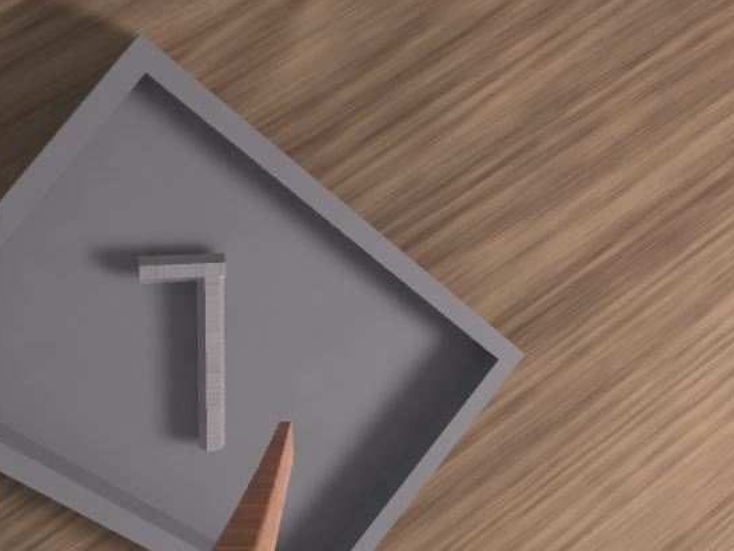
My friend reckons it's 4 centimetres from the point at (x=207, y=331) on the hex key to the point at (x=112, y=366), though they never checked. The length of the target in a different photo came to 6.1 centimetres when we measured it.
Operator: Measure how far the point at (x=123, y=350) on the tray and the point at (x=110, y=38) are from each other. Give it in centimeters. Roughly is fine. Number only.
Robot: 10
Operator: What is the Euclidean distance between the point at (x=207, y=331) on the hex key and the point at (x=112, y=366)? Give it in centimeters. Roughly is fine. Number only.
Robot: 3
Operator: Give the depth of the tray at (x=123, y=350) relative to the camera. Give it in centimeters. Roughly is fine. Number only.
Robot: 27
